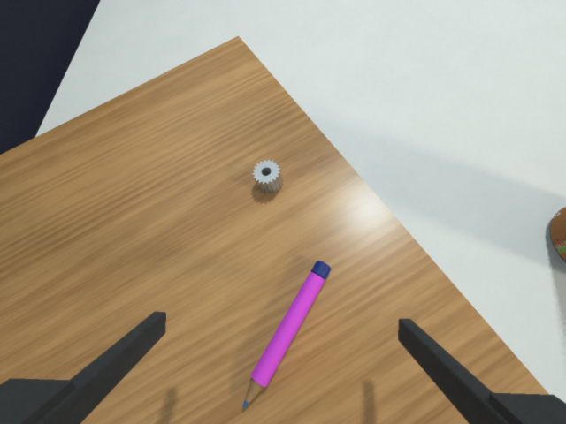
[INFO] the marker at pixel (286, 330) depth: 0.16 meters
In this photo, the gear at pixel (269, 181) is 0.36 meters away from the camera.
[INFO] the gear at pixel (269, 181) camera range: 0.36 meters
